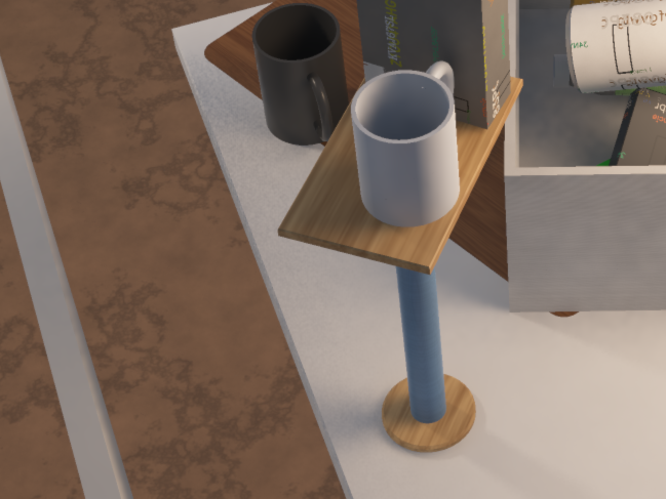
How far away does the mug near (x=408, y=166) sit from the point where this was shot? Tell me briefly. 121 cm.
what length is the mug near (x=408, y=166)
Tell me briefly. About 10 cm.
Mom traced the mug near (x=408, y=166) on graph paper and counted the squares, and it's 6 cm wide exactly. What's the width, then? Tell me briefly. 6 cm
